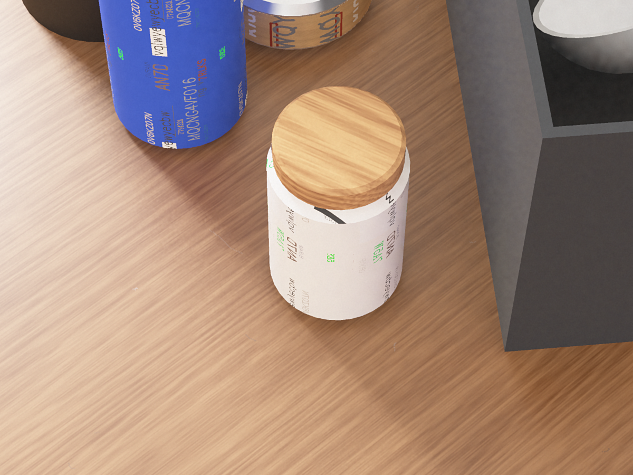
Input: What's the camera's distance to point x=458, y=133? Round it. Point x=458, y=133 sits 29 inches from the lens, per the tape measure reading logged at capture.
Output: Based on your figure, 29 inches.
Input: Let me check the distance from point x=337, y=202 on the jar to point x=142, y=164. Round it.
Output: I get 5 inches.
